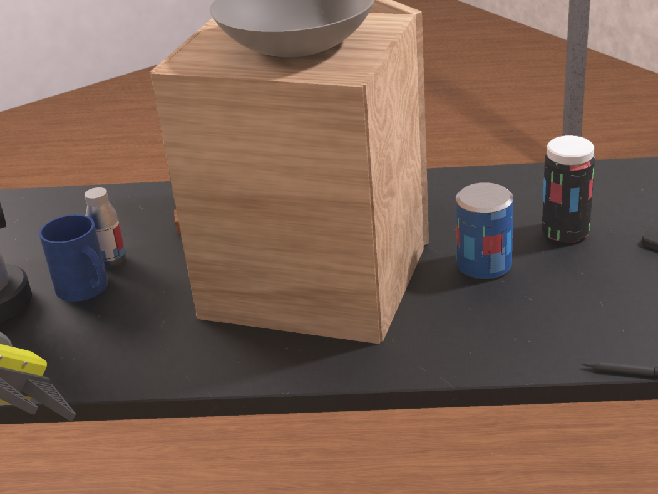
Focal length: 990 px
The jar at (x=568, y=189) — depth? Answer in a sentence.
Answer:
I'd say 1.312 meters.
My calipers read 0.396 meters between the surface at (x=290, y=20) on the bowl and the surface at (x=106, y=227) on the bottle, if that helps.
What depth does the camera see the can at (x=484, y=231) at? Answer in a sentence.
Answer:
The camera is 1.261 meters from the can at (x=484, y=231).
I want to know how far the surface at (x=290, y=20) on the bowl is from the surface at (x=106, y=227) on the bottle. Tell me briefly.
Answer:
Straight line: 0.396 meters.
